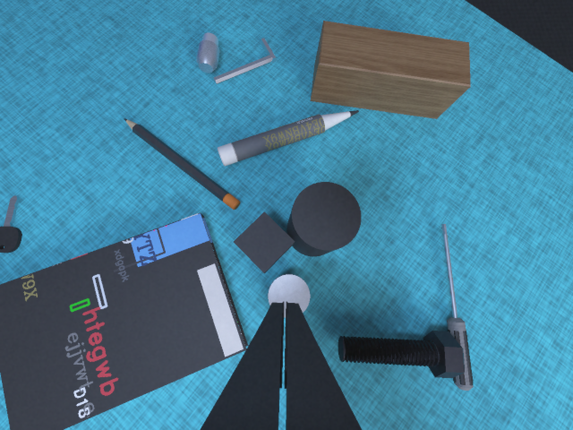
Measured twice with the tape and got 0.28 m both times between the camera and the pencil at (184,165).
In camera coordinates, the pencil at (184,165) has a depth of 0.28 m.
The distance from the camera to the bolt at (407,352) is 0.237 m.
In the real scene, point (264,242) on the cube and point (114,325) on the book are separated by 0.151 m, point to point.
